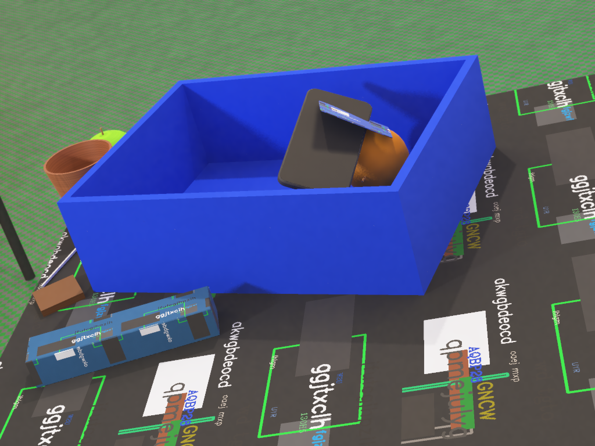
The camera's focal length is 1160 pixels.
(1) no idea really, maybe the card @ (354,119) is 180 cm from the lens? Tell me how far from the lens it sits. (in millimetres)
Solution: 1294mm.
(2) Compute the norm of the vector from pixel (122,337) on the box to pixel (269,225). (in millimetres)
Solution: 186mm.
